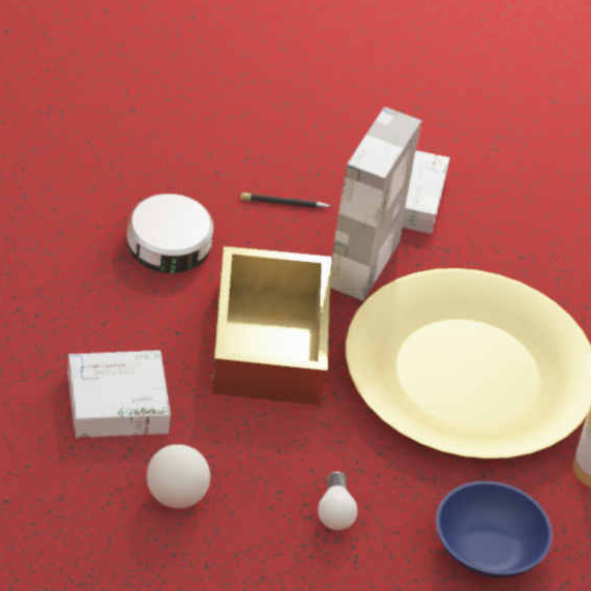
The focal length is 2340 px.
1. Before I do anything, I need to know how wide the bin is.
0.1 meters.
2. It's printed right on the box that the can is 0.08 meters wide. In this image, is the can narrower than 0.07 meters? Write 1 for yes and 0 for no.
0
